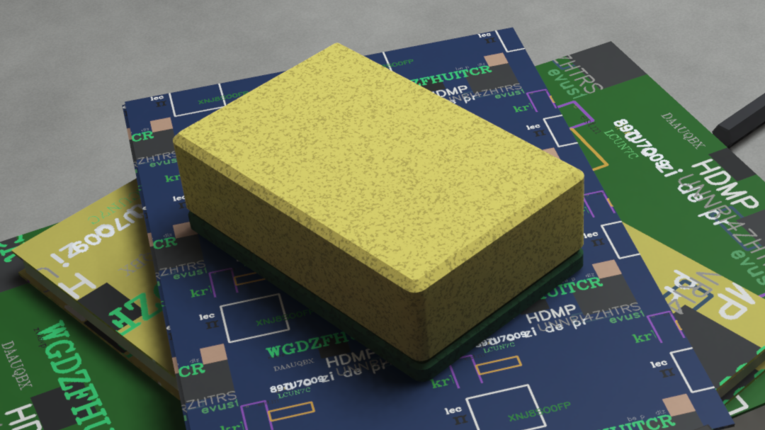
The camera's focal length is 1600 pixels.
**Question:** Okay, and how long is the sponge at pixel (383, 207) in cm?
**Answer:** 9.7

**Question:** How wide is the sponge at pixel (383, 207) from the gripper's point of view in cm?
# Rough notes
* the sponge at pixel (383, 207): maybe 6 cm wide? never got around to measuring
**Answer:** 6.6

